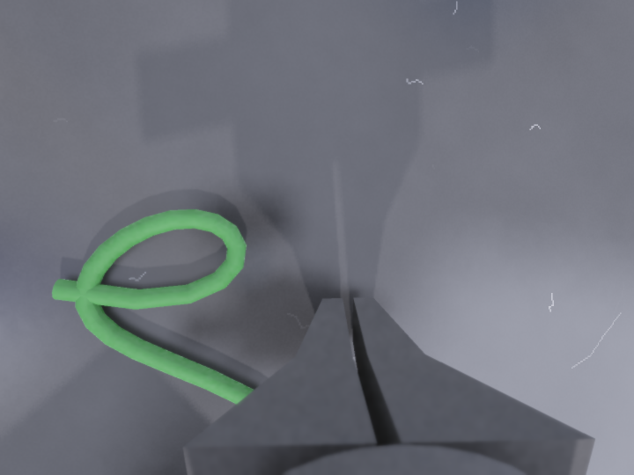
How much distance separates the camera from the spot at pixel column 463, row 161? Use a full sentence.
The z-distance from the camera to the spot at pixel column 463, row 161 is 14 cm.

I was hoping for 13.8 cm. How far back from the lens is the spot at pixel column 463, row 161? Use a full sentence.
The distance between the lens and the spot at pixel column 463, row 161 is 14 cm.

